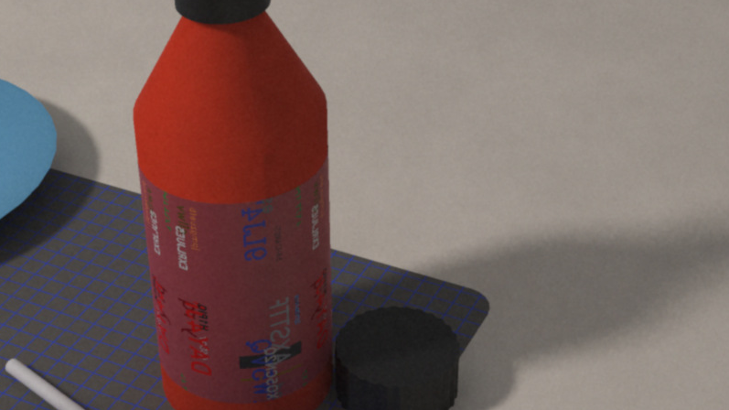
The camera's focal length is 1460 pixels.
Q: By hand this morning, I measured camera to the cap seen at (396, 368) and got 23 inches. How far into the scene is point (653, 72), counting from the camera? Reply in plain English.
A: Point (653, 72) sits 32.3 inches from the camera.
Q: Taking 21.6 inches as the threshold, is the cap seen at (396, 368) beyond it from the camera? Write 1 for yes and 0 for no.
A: 1
